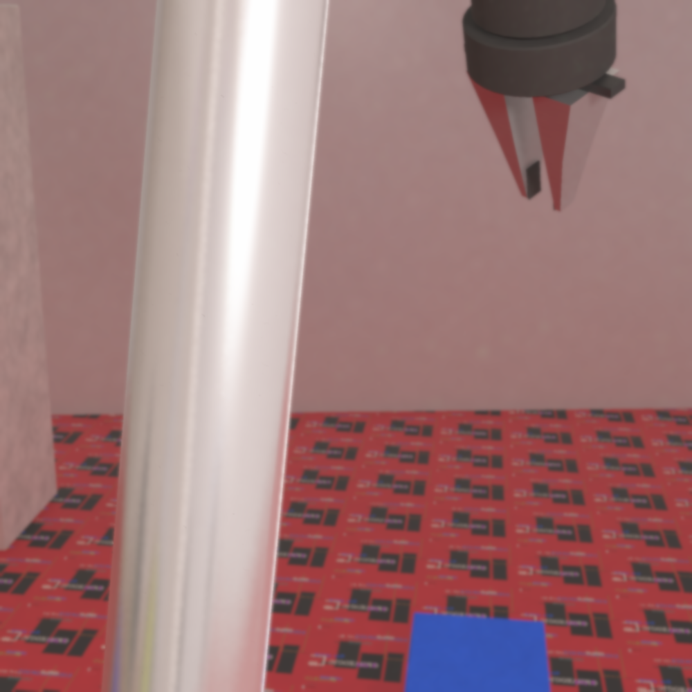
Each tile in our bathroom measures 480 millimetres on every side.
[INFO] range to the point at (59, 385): 3364 millimetres.
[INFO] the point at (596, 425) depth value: 3343 millimetres.
